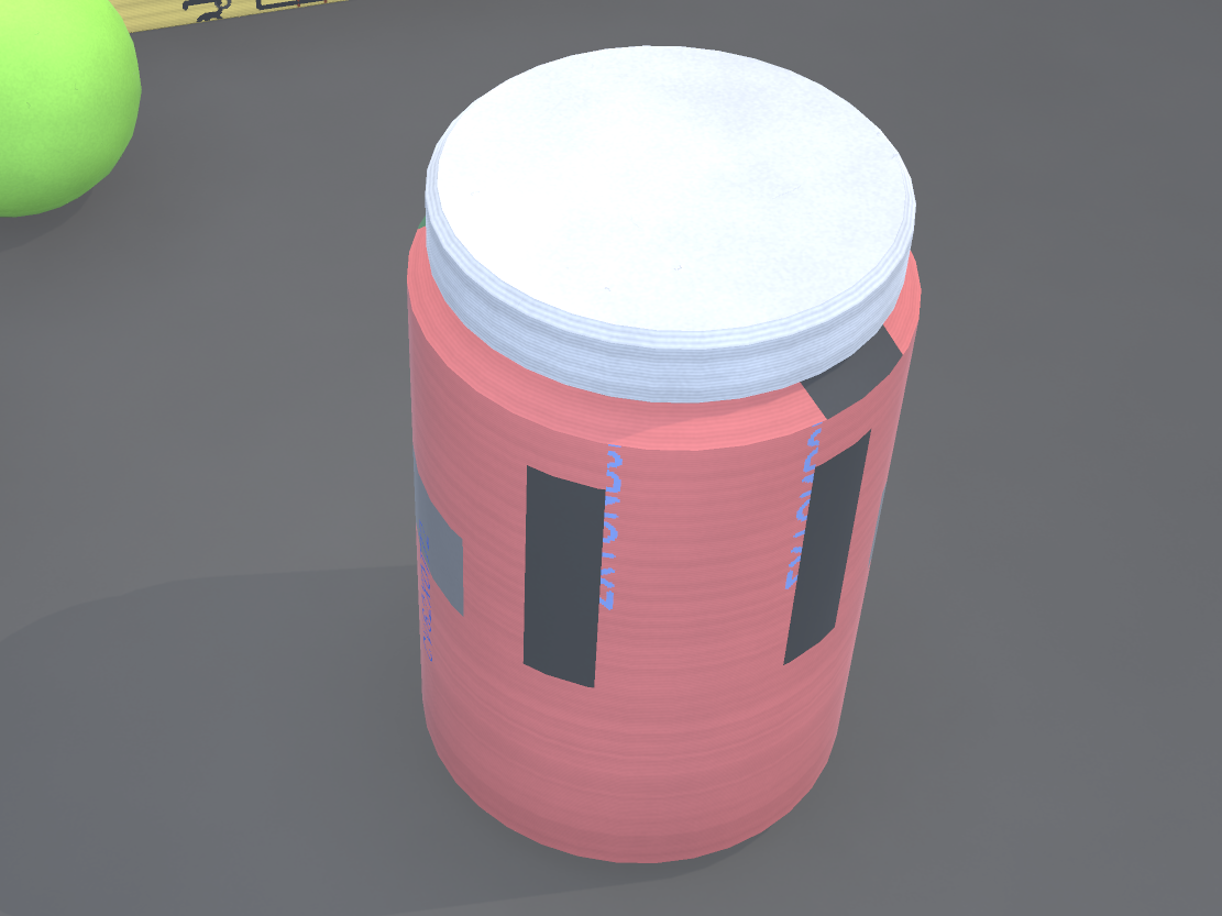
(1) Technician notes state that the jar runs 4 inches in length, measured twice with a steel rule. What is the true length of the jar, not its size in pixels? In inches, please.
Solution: 4 inches
